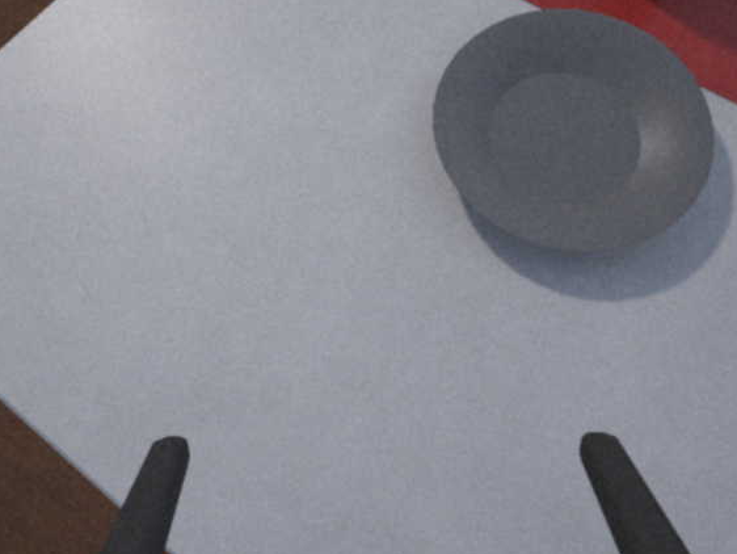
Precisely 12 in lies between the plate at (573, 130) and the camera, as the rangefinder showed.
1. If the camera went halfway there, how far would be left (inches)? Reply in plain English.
Going by the figure you gave, it's 6 in.
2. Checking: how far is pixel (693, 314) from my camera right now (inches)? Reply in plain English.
The camera is 11.1 in from pixel (693, 314).
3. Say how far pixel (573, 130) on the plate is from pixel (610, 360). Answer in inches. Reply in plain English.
I get 3.9 in.
